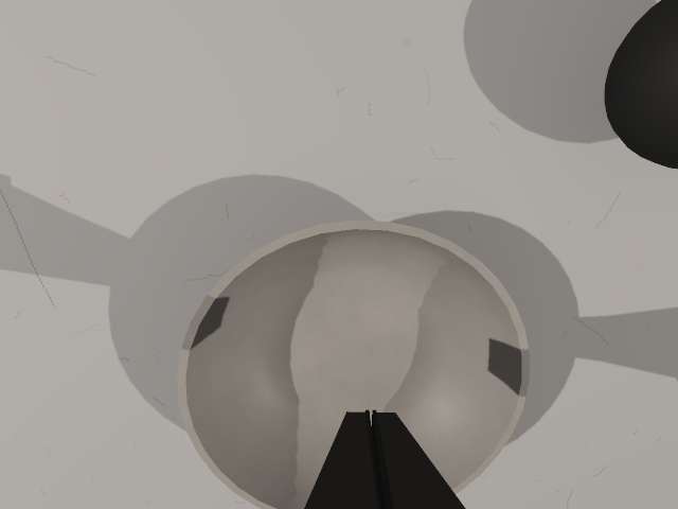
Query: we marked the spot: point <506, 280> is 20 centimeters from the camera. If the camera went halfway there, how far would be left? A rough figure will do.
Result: 10 centimeters
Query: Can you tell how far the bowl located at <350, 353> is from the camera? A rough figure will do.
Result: 20 centimeters
